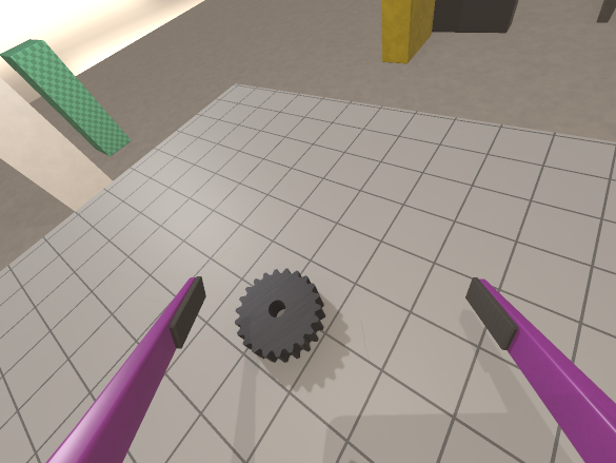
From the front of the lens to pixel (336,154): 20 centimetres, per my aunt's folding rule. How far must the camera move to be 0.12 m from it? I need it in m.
0.08 m
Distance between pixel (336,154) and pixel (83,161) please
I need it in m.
roughly 1.795 m
